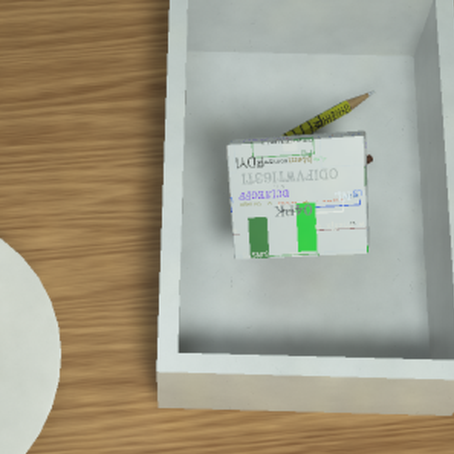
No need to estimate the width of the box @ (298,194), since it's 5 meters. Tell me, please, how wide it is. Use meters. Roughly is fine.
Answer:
I think there's been a mix-up: it looks like 0.08 meters, not 5 meters.
